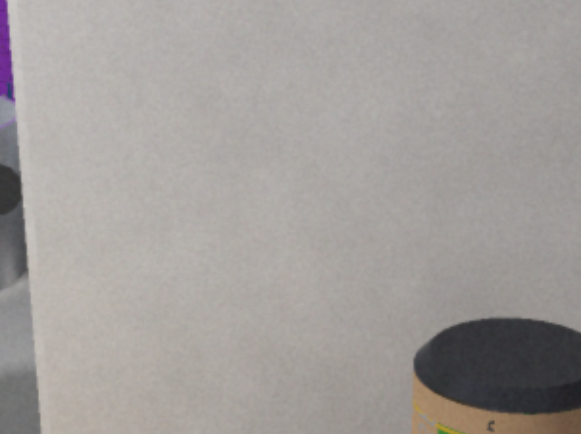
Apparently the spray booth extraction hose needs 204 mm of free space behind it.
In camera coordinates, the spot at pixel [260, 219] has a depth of 377 mm.
